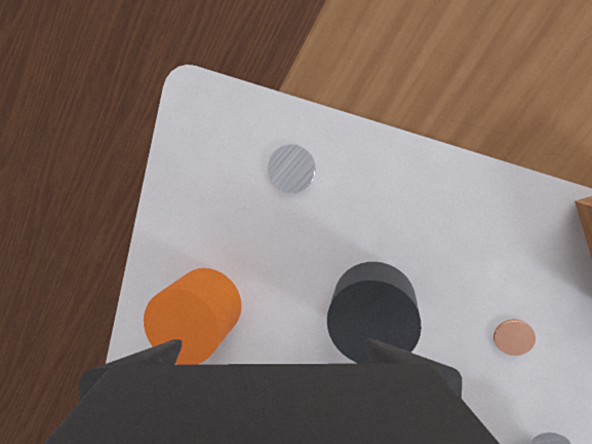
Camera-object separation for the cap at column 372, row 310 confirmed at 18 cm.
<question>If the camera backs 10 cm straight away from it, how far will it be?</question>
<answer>28 cm.</answer>
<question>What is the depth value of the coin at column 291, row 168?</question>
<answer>20.2 cm.</answer>
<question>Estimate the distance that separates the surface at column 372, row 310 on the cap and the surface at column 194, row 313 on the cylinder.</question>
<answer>8.5 cm.</answer>
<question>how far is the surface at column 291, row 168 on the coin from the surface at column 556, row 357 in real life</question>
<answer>15.7 cm.</answer>
